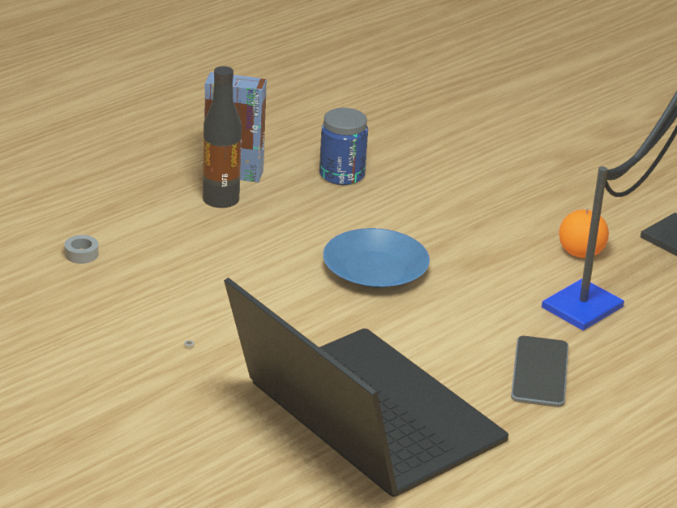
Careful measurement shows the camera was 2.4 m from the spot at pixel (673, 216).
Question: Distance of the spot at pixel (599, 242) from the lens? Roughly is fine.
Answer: about 2.3 m

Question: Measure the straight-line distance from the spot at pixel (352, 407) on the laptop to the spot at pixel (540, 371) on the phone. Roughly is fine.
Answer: about 0.3 m

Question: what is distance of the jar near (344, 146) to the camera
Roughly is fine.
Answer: about 2.4 m

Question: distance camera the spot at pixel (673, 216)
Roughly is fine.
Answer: 2.4 m

